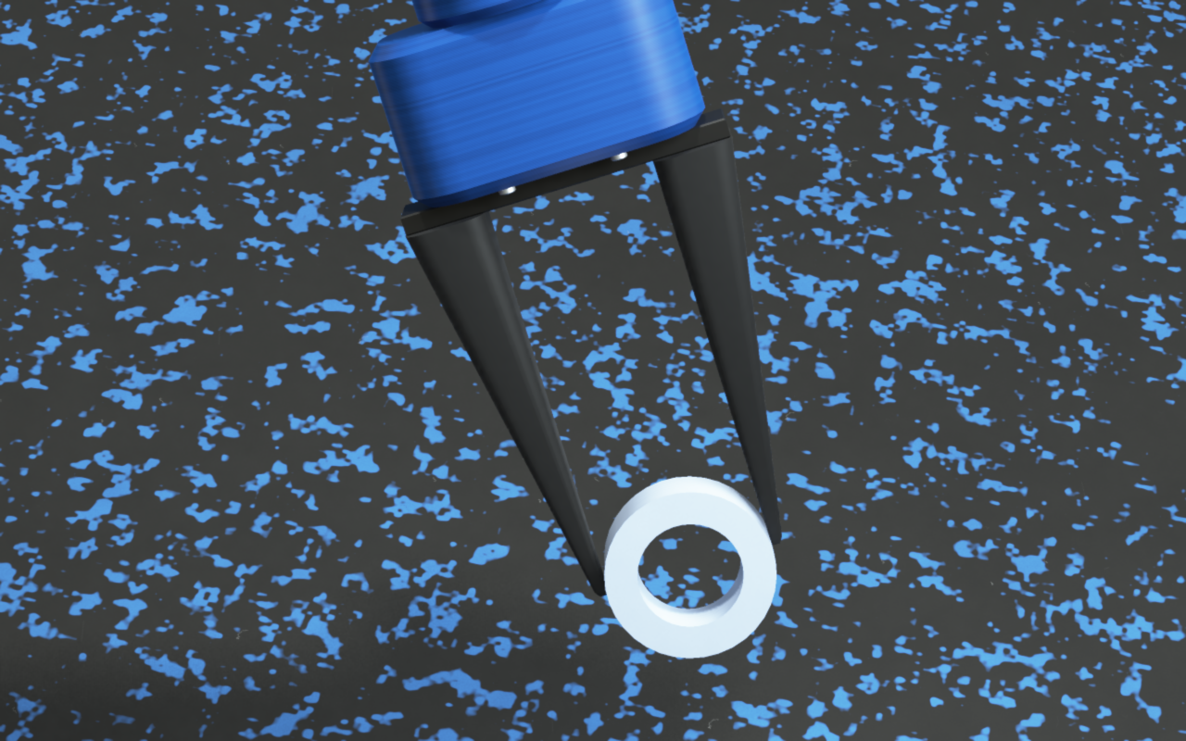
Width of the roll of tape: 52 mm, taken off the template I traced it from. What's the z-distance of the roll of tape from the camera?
1038 mm from the camera.
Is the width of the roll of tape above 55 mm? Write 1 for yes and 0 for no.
0
